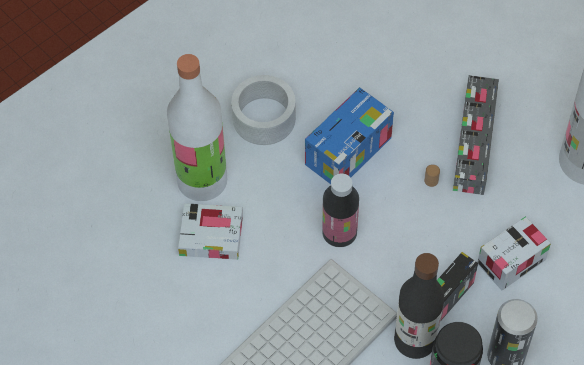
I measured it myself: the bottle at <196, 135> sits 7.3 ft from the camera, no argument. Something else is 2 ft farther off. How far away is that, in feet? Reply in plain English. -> It works out to 9.3 ft.
